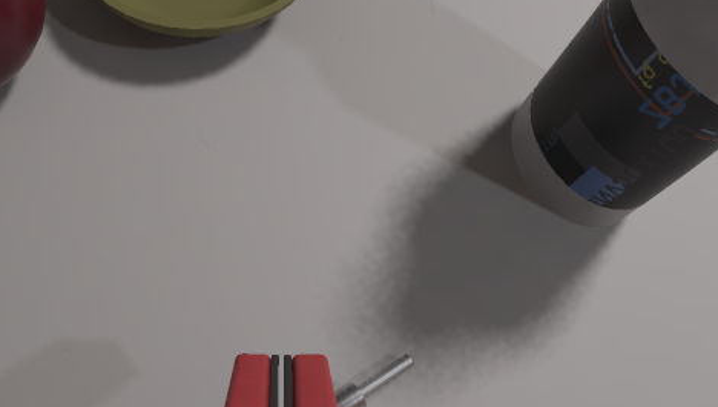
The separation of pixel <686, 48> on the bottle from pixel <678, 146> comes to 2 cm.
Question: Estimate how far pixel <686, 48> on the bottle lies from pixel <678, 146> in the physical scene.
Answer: It's 2 cm.

